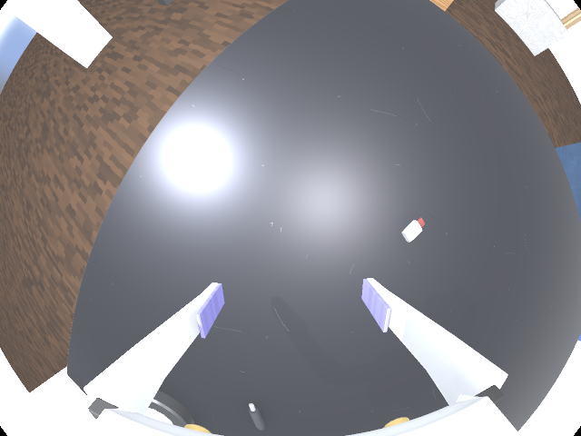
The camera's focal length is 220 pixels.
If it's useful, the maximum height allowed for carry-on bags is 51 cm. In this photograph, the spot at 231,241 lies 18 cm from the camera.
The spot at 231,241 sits 18 cm from the camera.
